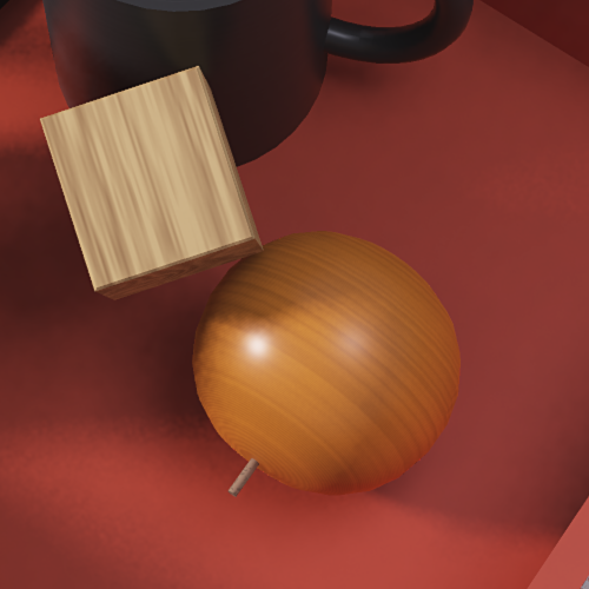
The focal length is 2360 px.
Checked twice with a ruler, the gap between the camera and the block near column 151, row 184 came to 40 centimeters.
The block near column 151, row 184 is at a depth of 40 centimeters.
